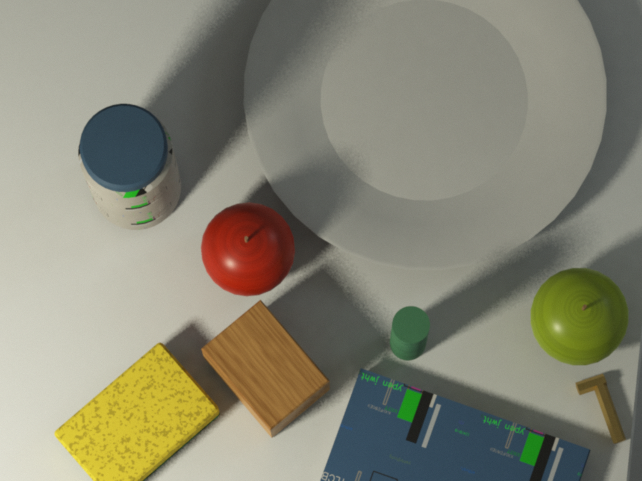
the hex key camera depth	6.1 feet.
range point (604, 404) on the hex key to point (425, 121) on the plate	0.8 feet.
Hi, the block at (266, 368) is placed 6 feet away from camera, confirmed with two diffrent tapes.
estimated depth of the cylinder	5.9 feet.
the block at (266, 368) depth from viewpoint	6 feet.
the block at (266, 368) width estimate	0.2 feet.
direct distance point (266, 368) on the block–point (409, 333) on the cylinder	0.3 feet.
